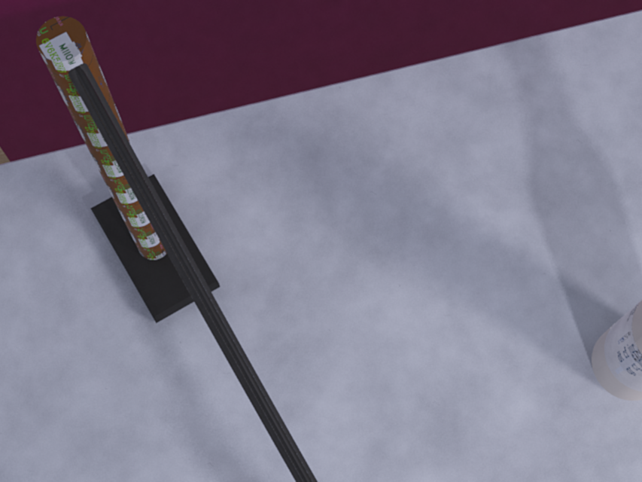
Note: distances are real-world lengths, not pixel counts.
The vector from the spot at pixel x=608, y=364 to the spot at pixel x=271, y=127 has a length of 33.2cm.
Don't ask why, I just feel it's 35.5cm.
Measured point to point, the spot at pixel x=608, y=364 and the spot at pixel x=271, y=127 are 33.2cm apart.
